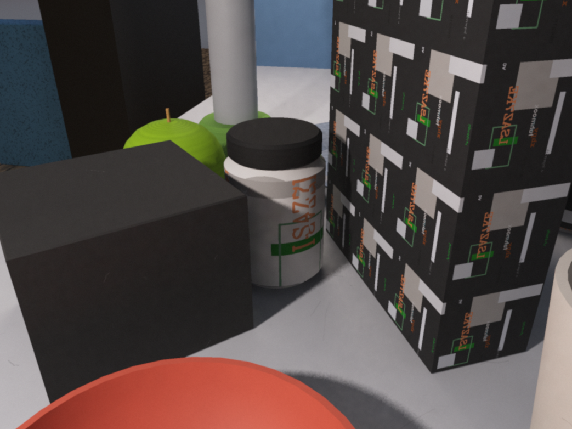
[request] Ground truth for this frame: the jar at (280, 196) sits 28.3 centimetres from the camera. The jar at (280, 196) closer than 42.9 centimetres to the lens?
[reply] yep
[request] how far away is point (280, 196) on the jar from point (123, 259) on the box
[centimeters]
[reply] 9.7 centimetres
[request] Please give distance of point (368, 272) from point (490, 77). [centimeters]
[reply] 15.6 centimetres
